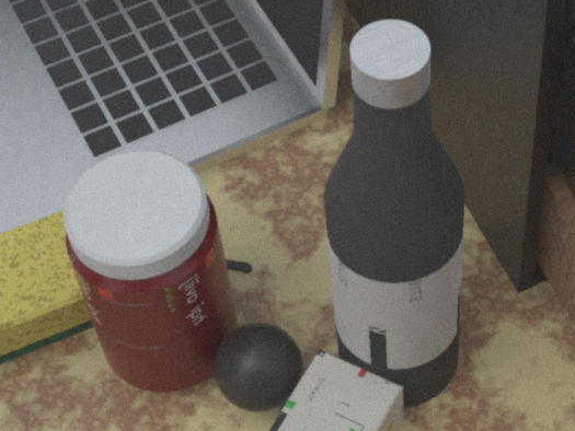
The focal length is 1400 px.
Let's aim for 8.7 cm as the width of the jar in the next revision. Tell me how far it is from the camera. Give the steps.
True size ≈ 6.5 cm
Endpoints: (84, 296), (222, 246)
Size in pixels = √((222 − 84)² + (296 − 246)²) = 147 px
Depth = focal length × true size ÷ size in pixels = 1400 × 6.5 ÷ 147 = 61.9 cm
